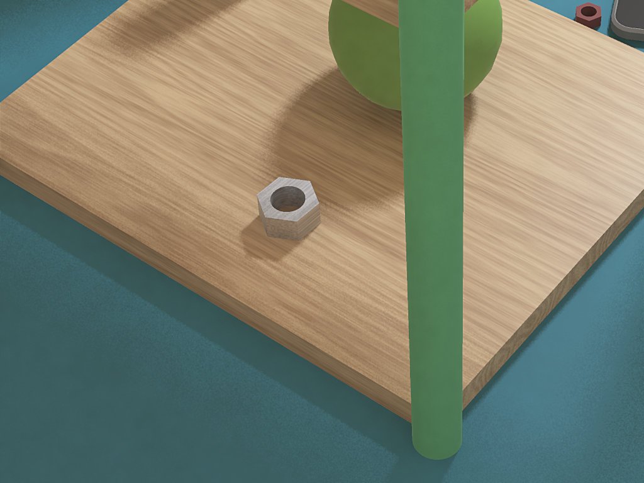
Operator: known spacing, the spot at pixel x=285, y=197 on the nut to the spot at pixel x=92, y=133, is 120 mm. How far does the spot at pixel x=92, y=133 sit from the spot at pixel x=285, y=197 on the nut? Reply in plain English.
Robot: 120 mm
